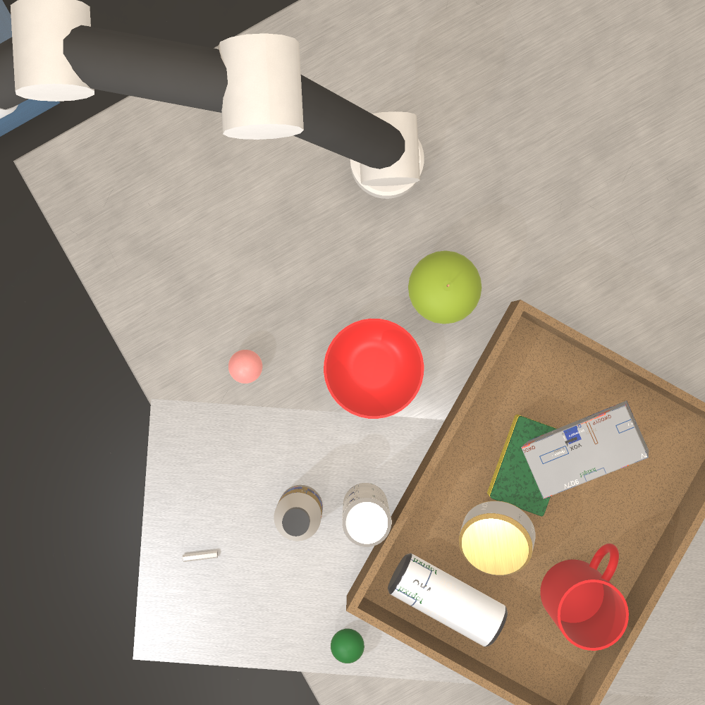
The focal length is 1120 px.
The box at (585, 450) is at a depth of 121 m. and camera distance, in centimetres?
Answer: It looks closer to 121 centimeters, so I'd double-check that 121 m.
